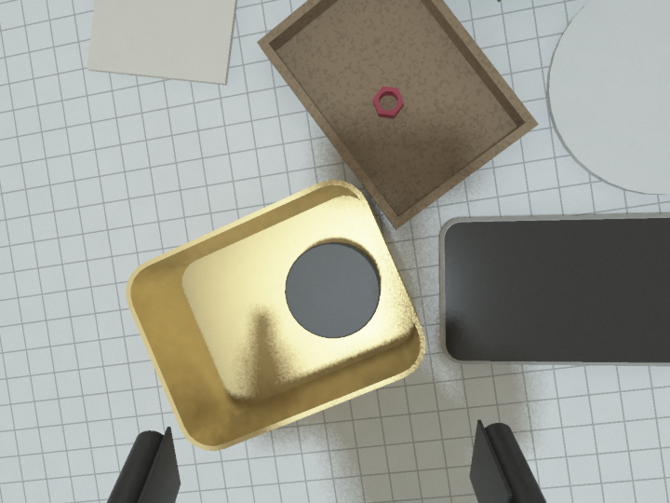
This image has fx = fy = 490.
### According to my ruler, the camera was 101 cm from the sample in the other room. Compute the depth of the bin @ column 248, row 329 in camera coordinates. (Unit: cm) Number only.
24.6

